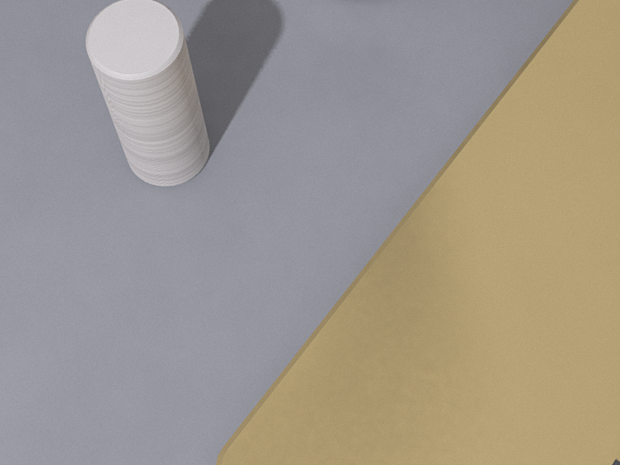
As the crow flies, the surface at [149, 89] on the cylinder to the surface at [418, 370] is 115 millimeters.
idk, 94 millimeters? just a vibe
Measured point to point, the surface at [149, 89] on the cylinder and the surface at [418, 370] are 115 millimeters apart.
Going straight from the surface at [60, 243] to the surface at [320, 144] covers 93 millimeters.
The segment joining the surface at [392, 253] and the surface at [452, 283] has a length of 21 millimeters.
